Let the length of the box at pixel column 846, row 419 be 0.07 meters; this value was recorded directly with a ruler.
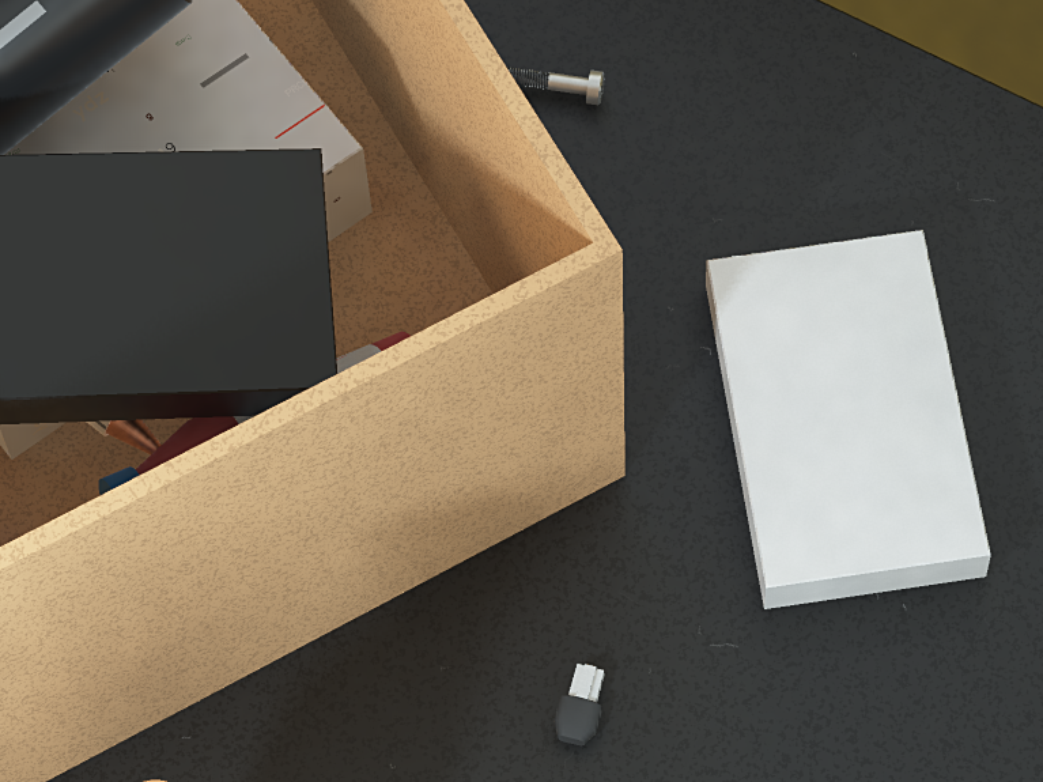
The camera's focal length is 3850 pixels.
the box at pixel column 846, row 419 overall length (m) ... 0.07
